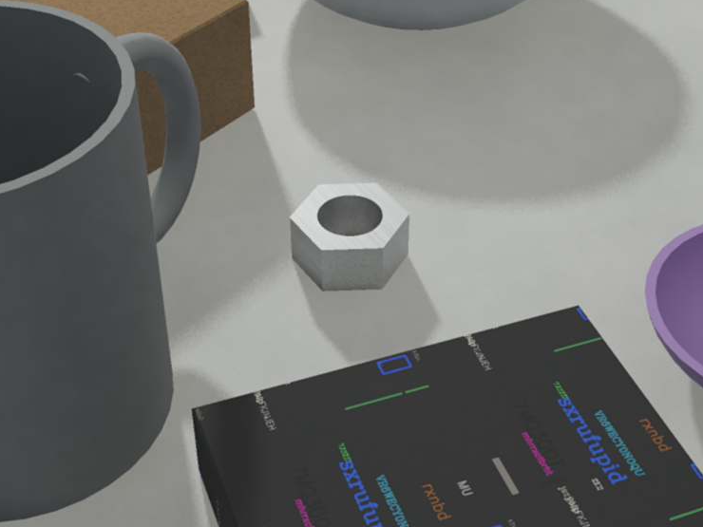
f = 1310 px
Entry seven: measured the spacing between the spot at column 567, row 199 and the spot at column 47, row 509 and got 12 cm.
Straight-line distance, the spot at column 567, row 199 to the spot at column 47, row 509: 12 cm.
